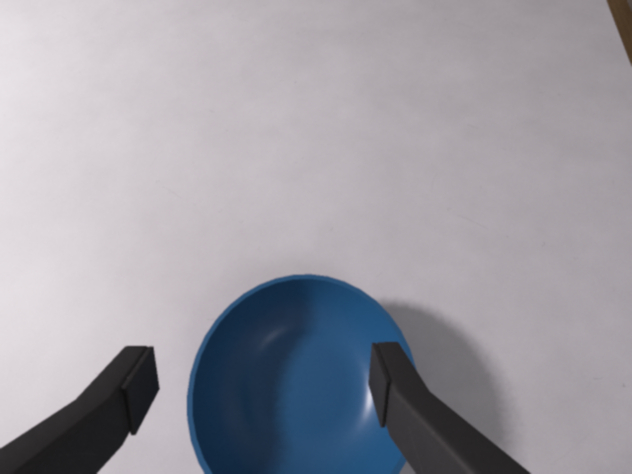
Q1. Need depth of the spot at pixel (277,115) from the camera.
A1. 12.3 inches

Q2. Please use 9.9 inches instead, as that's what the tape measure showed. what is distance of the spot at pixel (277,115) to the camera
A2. 9.9 inches

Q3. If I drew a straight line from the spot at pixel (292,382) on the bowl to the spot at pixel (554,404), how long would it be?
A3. 4.7 inches

